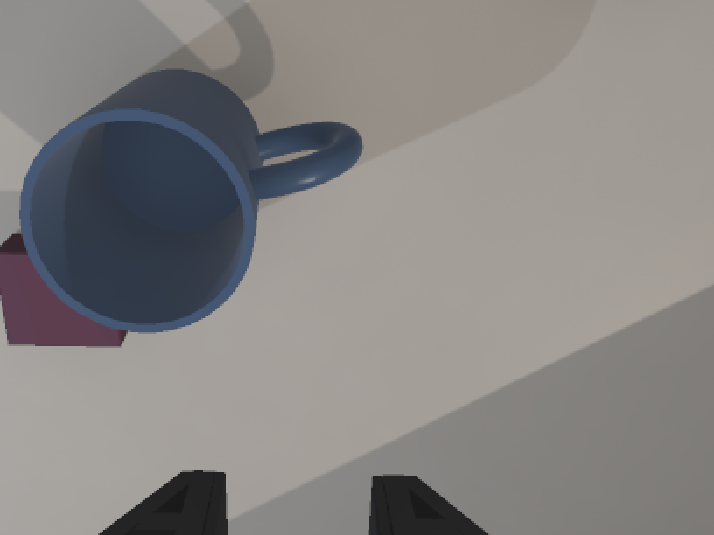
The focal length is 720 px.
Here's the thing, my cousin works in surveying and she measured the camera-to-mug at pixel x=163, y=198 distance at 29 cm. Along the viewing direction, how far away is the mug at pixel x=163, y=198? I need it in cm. 29
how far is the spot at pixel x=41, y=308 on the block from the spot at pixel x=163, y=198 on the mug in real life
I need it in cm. 6.7
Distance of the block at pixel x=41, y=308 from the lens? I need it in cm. 28.1
